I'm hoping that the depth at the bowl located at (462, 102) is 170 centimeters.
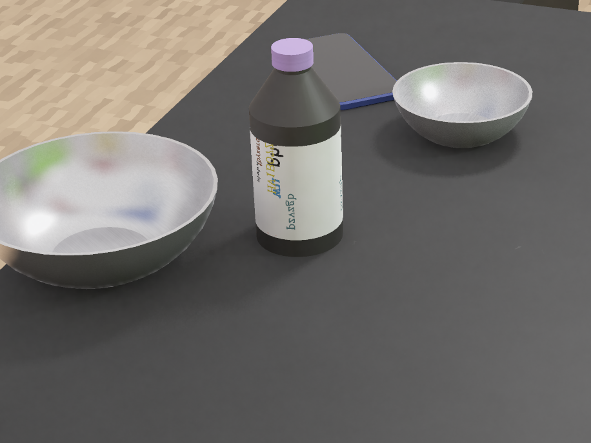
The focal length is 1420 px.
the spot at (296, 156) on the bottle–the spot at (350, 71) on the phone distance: 32 centimeters.
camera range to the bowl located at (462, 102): 127 centimeters.
